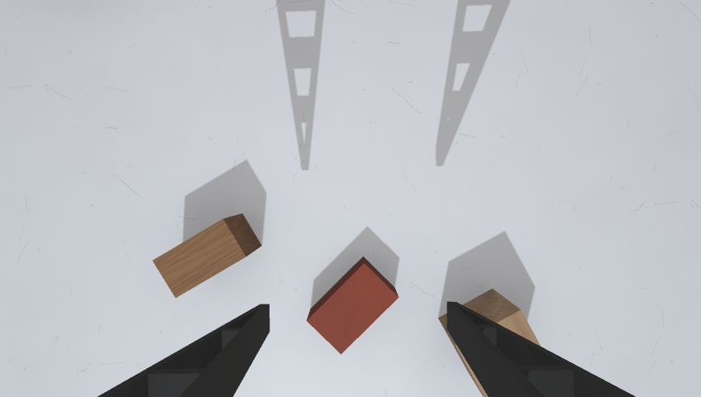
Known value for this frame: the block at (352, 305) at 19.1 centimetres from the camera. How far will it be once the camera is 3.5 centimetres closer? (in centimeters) 15.6 centimetres
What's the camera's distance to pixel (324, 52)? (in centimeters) 20.3 centimetres
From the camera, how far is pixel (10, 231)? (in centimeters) 20.8 centimetres
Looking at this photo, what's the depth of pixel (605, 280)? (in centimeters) 20.8 centimetres
